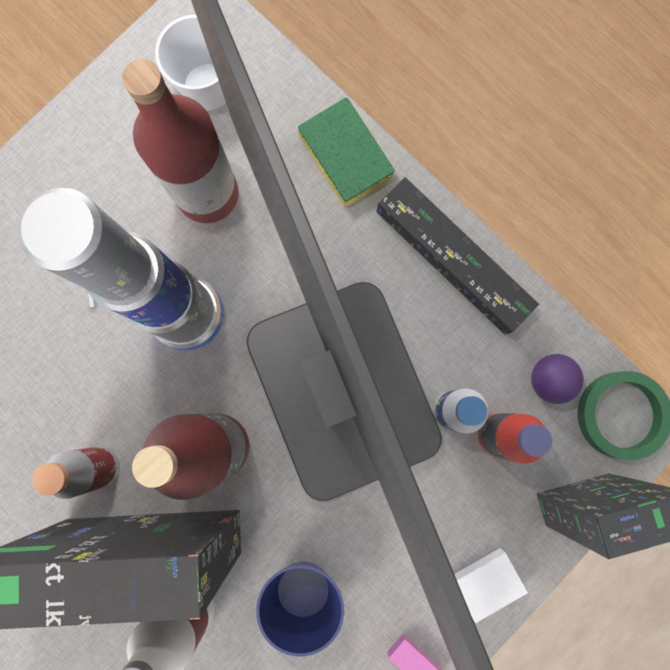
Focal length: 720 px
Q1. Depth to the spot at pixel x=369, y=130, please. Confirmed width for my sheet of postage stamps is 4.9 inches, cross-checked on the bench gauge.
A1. ~34.4 inches

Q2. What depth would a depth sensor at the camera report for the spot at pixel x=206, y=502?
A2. ~32.5 inches

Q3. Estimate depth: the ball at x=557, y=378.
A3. ~31 inches

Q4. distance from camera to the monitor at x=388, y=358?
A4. ~32.9 inches

